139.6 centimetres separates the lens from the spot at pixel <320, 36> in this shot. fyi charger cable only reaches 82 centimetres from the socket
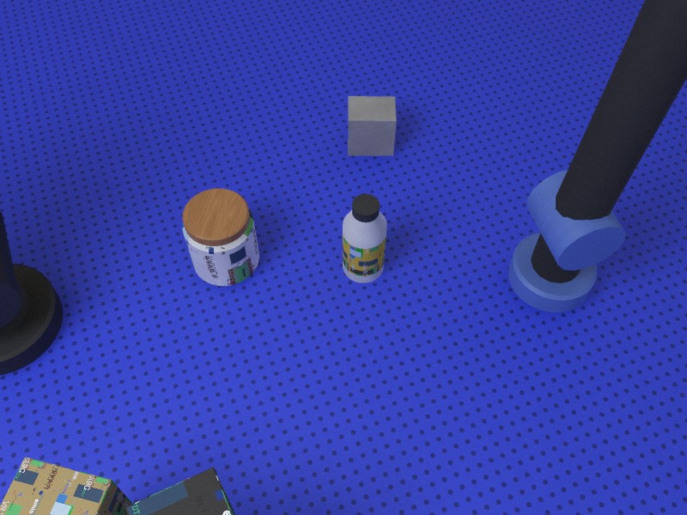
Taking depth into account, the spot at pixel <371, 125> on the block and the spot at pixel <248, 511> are 61.9 centimetres apart.
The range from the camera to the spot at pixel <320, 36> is 139.6 centimetres.
